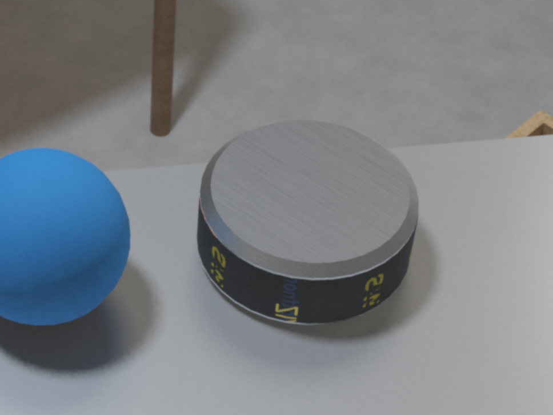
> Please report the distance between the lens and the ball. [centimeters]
67.1 centimeters
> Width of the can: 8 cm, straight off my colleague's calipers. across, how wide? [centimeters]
8 centimeters
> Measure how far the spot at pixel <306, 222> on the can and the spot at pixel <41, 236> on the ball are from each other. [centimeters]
10.2 centimeters
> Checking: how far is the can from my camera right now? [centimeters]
68.8 centimeters
